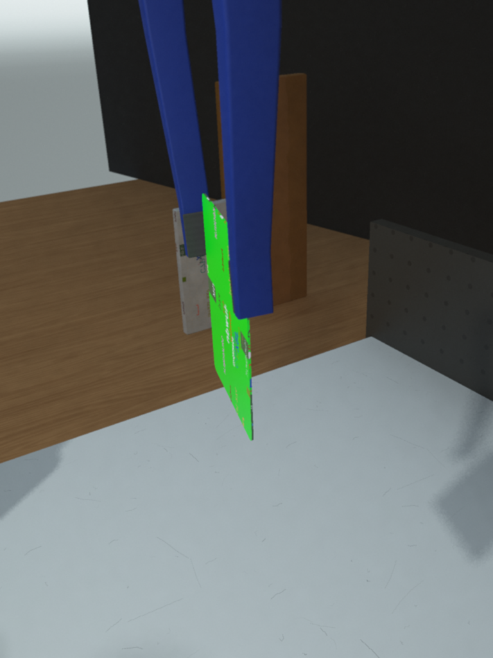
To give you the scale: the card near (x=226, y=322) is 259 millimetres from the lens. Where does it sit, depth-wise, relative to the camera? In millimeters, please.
259
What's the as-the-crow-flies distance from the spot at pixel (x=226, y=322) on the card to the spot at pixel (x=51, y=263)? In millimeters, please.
3175
